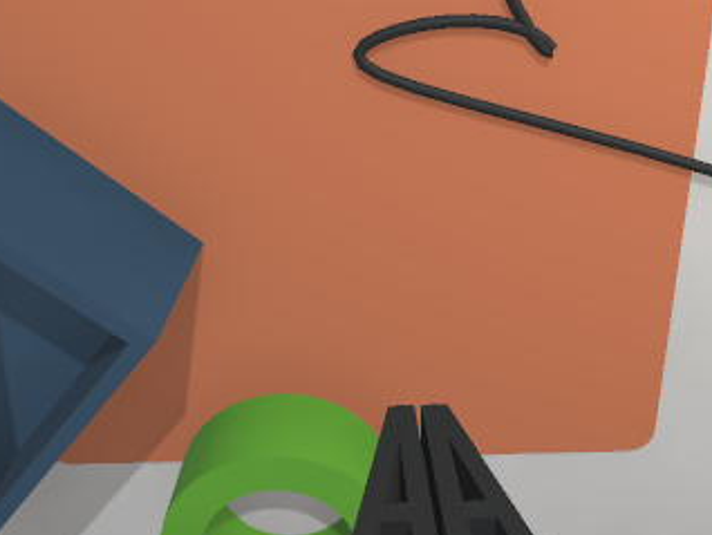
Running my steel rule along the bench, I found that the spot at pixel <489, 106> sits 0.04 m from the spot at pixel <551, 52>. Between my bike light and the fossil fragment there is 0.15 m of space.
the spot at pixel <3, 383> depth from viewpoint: 0.45 m.
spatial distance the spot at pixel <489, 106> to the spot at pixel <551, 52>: 0.04 m.
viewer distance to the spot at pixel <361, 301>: 0.43 m.
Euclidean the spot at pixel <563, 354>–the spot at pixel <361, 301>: 0.12 m.
